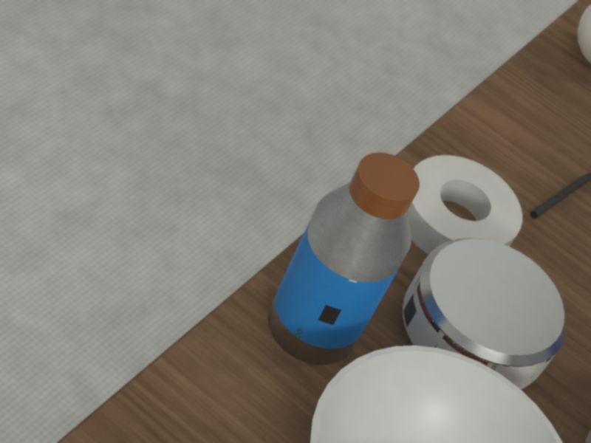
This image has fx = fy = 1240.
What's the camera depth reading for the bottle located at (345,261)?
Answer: The distance between the lens and the bottle located at (345,261) is 22.7 inches.
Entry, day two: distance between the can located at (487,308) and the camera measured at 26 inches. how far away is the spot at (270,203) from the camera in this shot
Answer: Measured from the camera, the spot at (270,203) is 75.9 inches away.
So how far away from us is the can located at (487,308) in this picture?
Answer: The depth of the can located at (487,308) is 26 inches.
